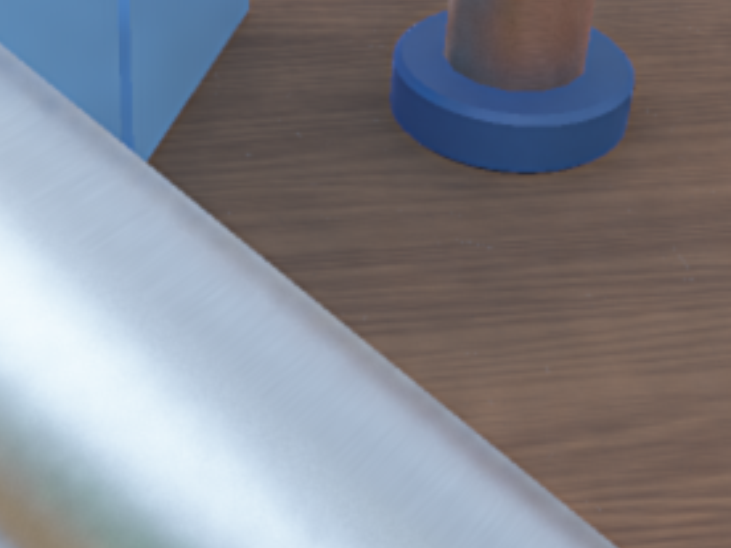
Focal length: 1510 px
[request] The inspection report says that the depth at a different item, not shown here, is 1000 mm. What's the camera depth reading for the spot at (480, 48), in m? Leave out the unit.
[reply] 0.756
